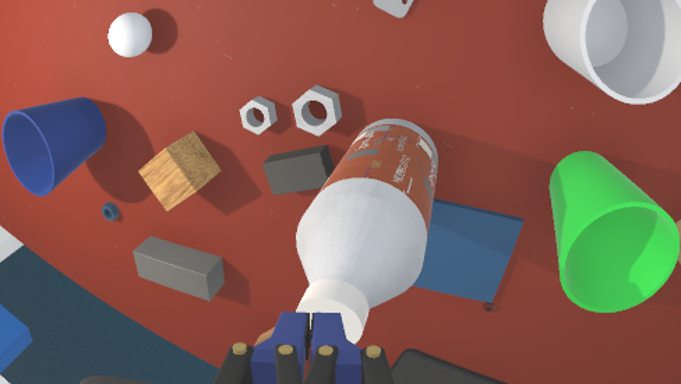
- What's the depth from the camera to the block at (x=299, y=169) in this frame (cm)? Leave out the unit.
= 33.6
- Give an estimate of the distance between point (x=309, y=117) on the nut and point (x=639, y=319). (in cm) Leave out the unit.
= 36.9
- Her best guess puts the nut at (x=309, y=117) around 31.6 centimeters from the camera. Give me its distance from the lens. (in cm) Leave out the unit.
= 32.7
